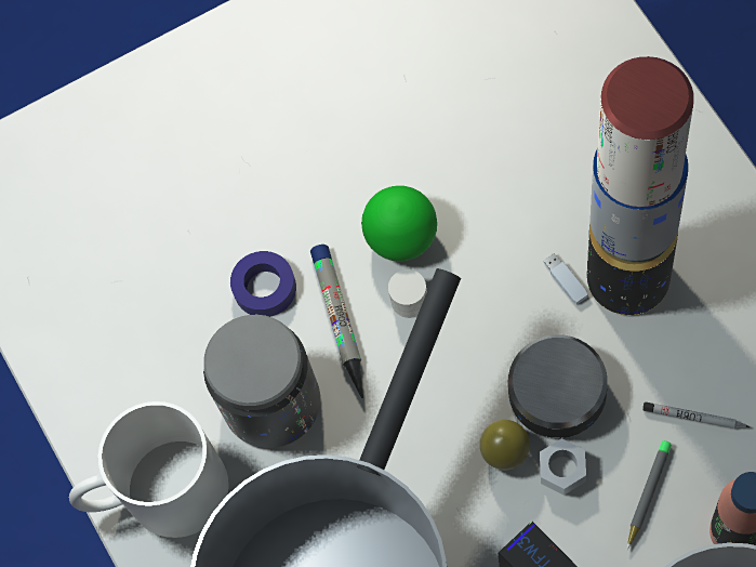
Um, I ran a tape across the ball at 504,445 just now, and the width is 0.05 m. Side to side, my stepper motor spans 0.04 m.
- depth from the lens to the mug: 1.81 m.
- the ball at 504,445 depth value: 1.77 m.
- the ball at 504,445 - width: 0.05 m.
